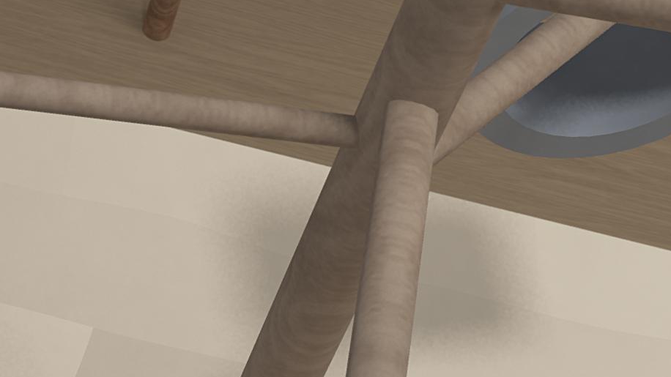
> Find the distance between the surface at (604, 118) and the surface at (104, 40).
147.1 cm
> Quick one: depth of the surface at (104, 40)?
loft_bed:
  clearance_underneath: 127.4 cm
218.6 cm
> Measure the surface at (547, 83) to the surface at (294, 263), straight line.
15.9 cm
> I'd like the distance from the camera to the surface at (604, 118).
75.2 cm
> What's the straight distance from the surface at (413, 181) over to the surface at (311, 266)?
8.6 cm
